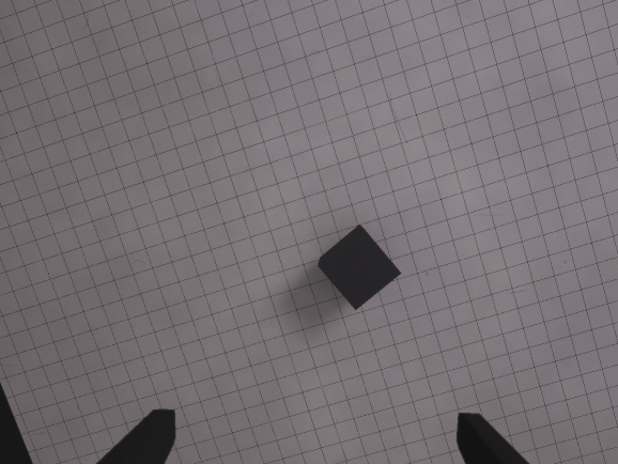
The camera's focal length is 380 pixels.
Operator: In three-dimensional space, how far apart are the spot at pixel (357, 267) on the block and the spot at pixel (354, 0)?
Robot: 5.5 inches.
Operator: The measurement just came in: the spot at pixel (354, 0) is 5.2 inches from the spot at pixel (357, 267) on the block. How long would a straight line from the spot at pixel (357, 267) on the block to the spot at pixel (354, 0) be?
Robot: 5.2 inches.
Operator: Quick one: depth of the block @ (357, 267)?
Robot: 6.8 inches.
